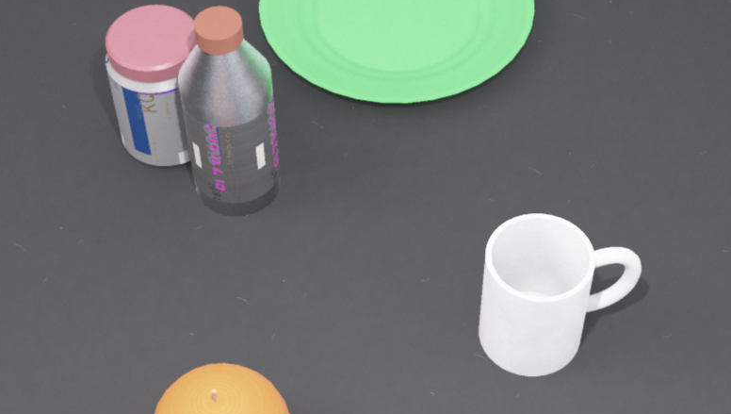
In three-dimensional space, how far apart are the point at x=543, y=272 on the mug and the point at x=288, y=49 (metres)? 0.277 metres
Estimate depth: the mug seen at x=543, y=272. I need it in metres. 0.924 metres
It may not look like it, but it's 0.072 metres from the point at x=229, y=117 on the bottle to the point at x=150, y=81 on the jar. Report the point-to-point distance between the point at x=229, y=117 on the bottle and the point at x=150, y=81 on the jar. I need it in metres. 0.072 metres
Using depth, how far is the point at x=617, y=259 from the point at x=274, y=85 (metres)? 0.317 metres
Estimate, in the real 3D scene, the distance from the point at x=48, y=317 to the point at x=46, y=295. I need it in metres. 0.018 metres
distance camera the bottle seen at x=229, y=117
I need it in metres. 0.906 metres
